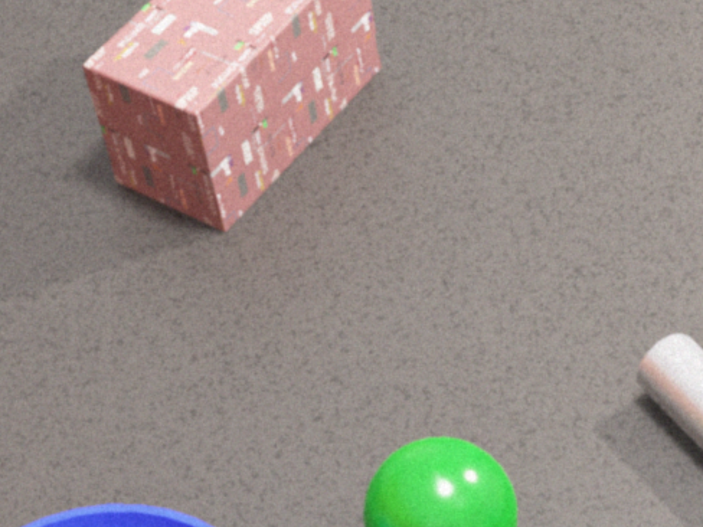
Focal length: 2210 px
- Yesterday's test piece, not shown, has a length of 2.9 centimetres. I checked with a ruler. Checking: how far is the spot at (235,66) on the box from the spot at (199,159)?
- 4.2 centimetres
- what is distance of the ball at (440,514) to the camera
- 78.1 centimetres
